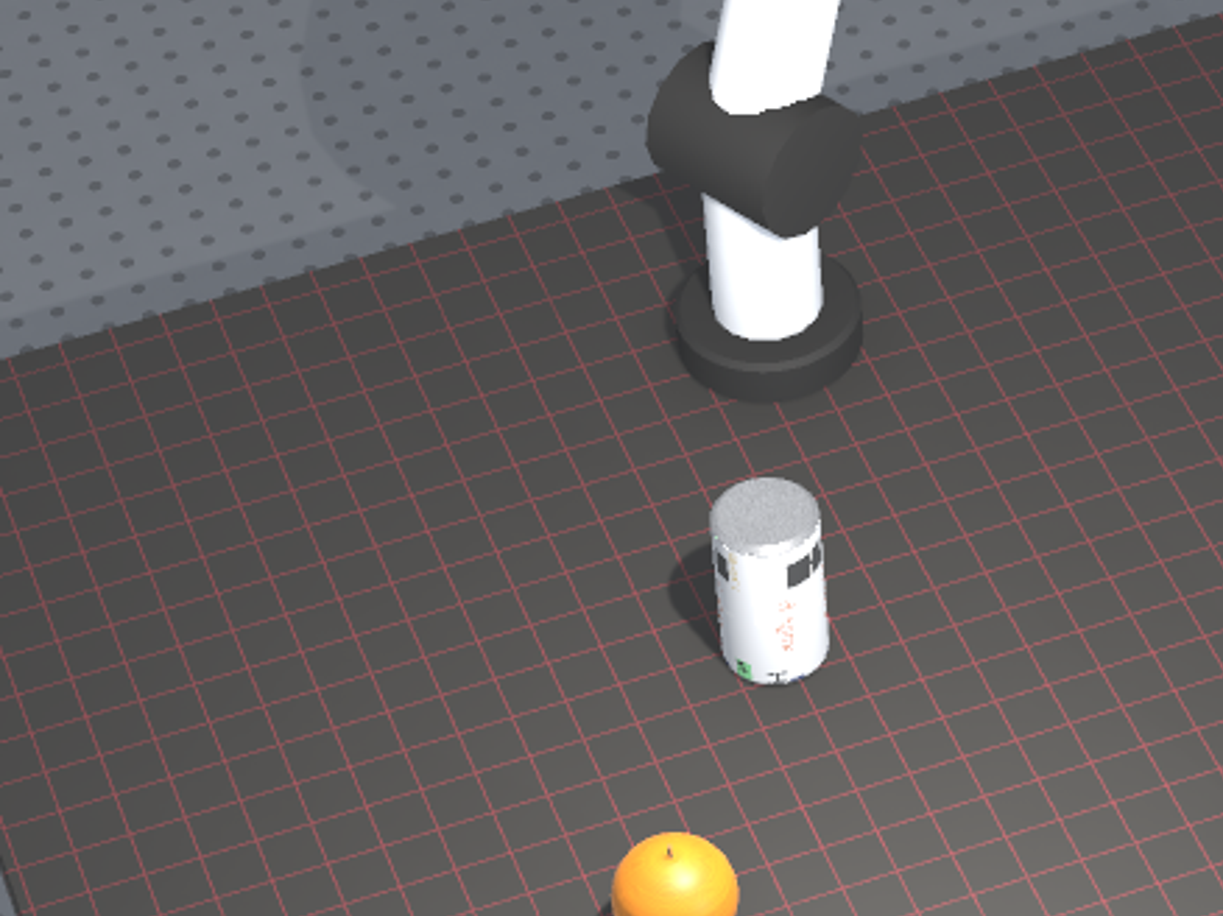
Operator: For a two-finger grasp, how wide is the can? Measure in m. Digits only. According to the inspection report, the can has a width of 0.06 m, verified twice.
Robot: 0.06
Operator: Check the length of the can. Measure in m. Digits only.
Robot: 0.12
